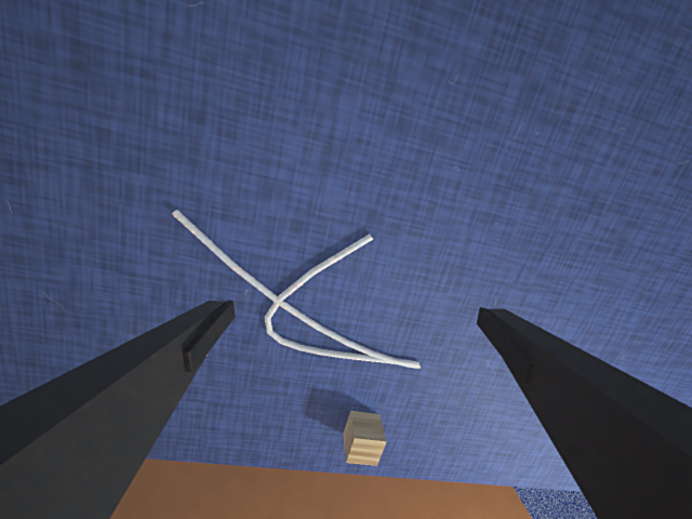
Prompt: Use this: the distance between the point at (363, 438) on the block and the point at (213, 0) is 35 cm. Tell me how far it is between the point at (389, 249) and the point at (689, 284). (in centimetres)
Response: 30.5 cm

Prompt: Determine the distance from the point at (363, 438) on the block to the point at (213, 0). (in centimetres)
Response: 35 cm

